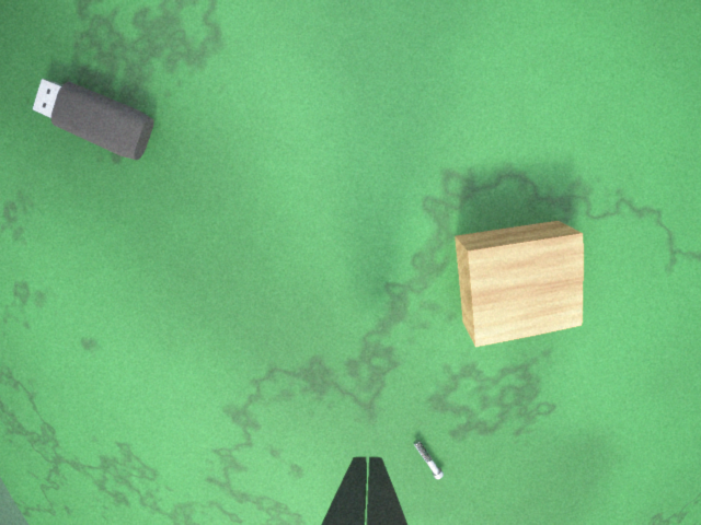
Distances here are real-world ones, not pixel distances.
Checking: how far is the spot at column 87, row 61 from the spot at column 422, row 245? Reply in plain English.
From the spot at column 87, row 61 to the spot at column 422, row 245 it is 0.139 meters.
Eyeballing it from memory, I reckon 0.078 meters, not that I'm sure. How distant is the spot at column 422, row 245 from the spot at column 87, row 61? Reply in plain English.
From the spot at column 87, row 61 to the spot at column 422, row 245 it is 0.139 meters.
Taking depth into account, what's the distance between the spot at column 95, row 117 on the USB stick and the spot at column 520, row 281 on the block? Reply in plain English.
Between the spot at column 95, row 117 on the USB stick and the spot at column 520, row 281 on the block, the distance is 0.15 meters.
